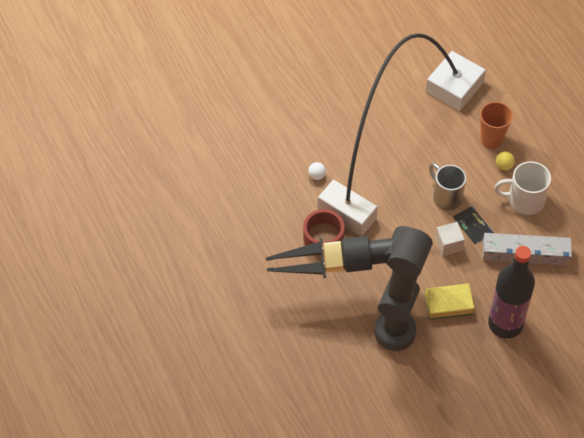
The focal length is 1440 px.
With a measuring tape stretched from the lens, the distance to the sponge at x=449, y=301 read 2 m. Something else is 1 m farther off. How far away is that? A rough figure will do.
3 m
